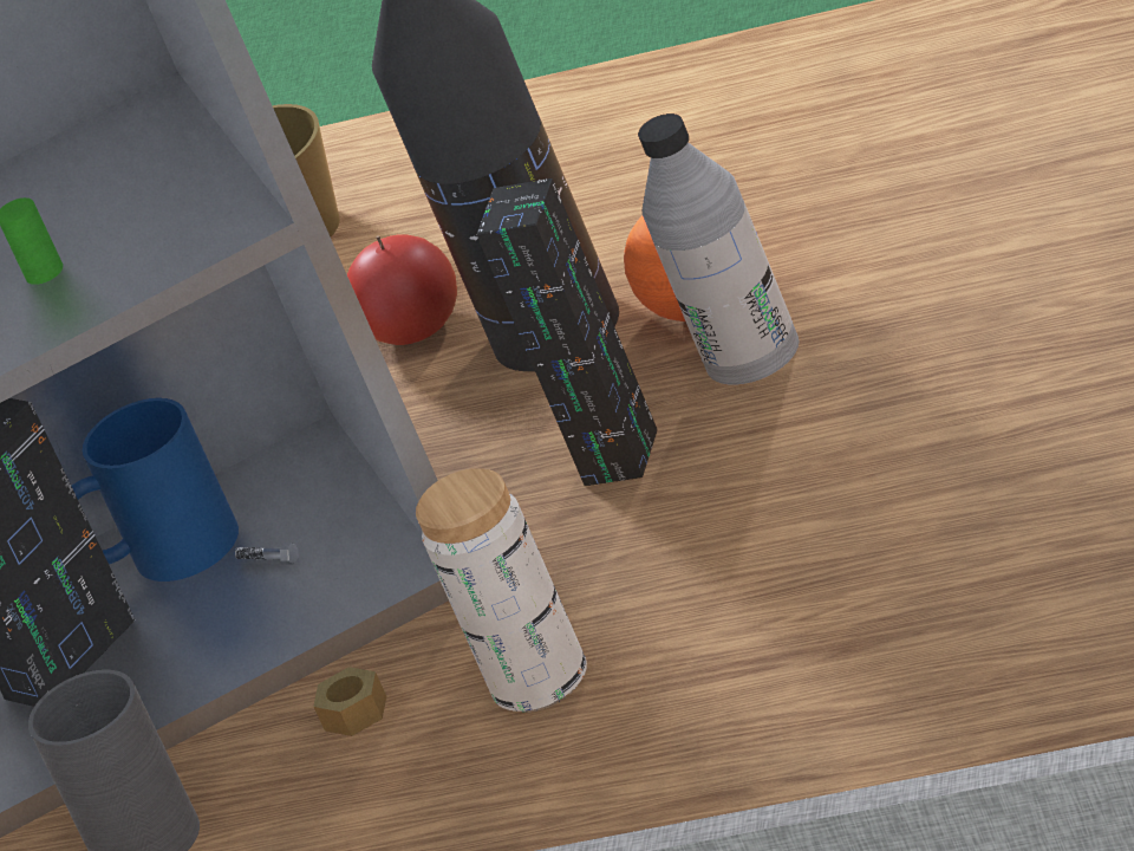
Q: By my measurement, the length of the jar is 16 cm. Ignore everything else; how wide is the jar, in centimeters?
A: 6 cm
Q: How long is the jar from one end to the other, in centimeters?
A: 16 cm
